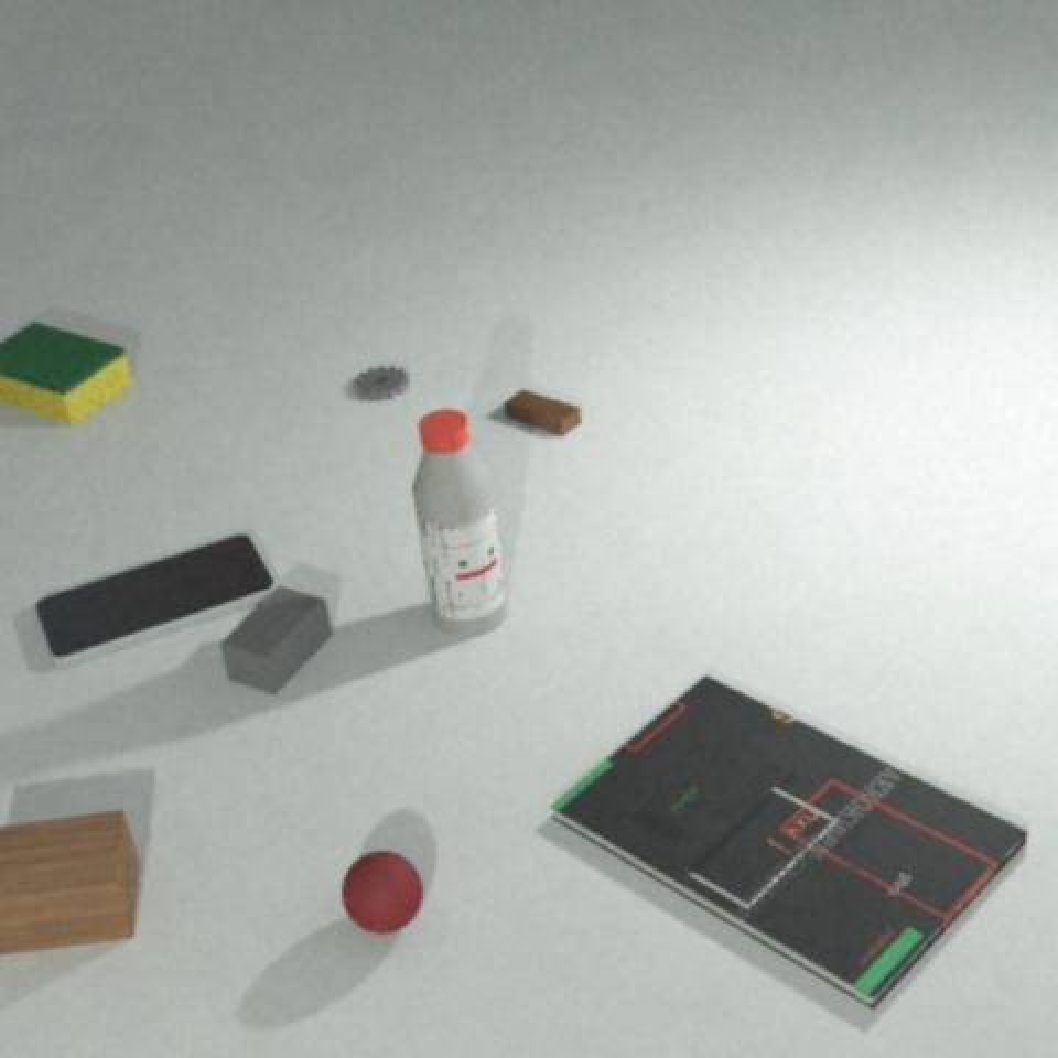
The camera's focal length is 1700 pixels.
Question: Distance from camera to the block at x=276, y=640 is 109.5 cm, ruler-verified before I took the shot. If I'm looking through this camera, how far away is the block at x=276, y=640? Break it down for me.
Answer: Distance = 109.5 cm, as given
No estimate is needed, so the answer is 109.5 cm.
